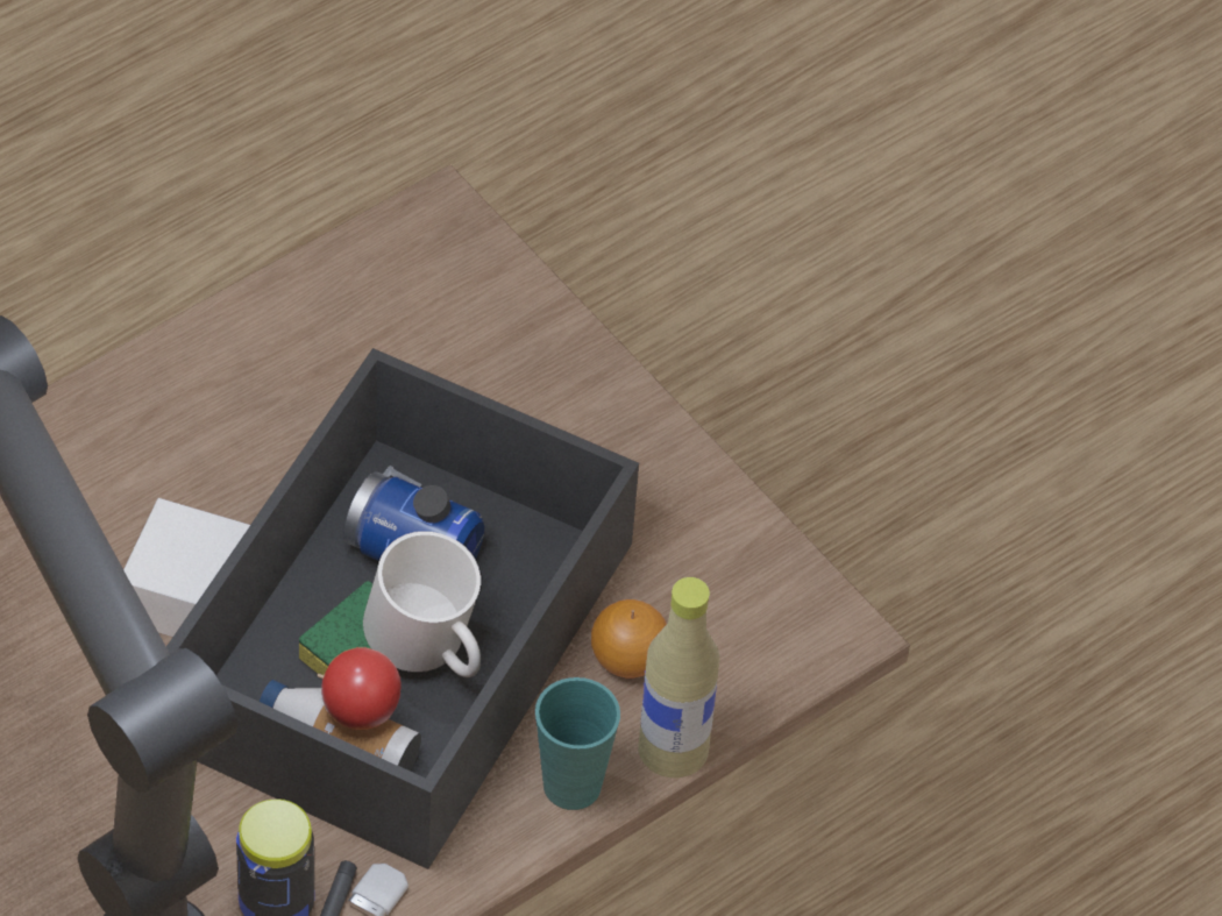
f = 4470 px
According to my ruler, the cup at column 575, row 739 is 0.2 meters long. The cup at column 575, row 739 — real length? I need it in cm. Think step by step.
True size ≈ 20.0 cm (from the question)
Answer: 20.0 cm
